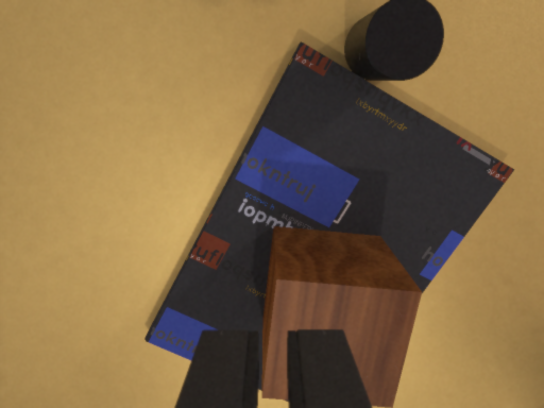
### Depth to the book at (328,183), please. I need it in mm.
185 mm

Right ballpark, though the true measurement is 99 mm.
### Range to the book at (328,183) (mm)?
99 mm

